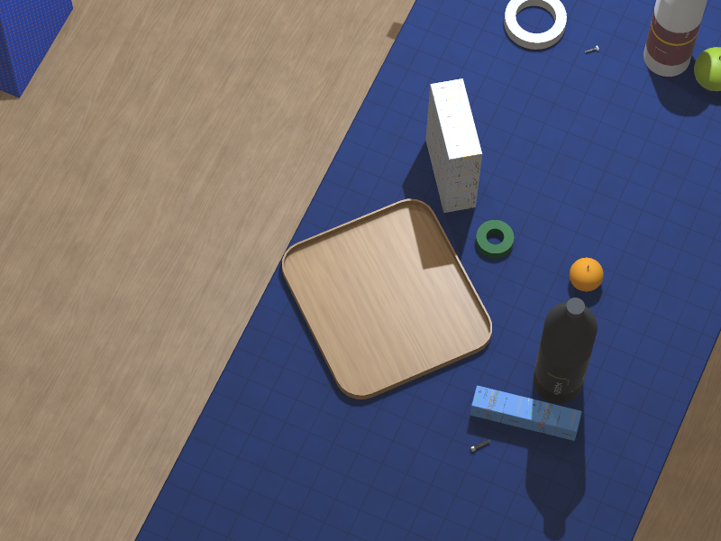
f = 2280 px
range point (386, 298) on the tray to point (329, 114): 109cm.
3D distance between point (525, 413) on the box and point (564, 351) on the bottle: 19cm.
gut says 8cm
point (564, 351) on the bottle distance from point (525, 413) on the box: 19cm.
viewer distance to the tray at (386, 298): 404cm.
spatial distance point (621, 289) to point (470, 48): 56cm.
